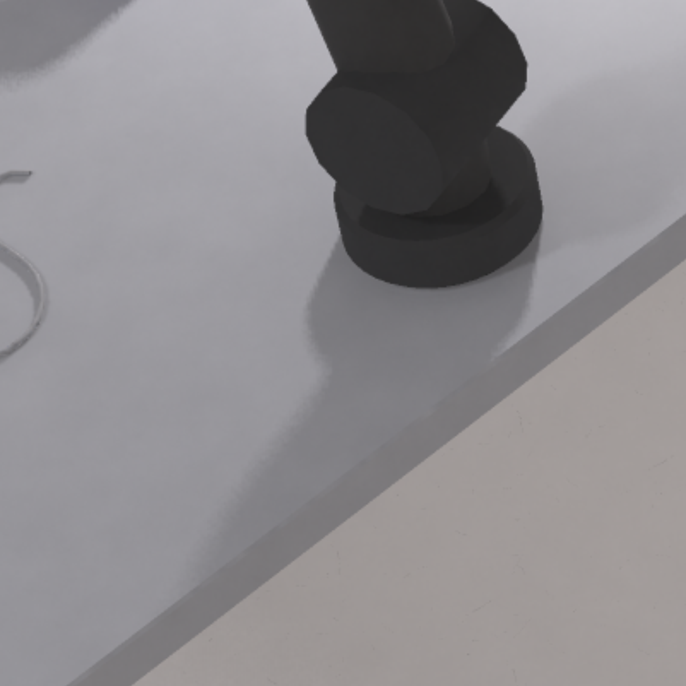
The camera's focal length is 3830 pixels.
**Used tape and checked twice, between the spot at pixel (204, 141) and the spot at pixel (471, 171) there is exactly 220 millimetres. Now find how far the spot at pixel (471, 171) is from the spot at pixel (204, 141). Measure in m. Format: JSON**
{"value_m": 0.22}

